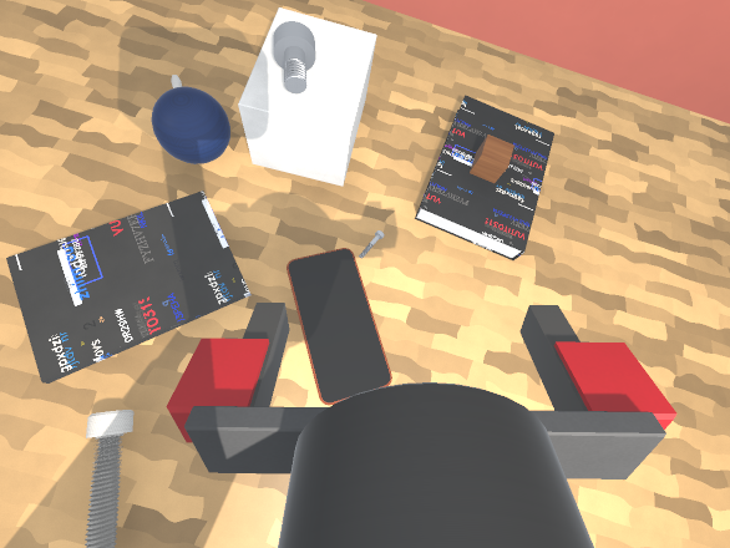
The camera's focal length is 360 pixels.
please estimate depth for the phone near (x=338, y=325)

around 35.8cm

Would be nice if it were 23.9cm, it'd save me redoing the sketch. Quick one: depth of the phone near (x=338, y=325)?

around 35.8cm

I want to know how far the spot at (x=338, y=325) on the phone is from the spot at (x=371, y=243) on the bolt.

around 9.7cm

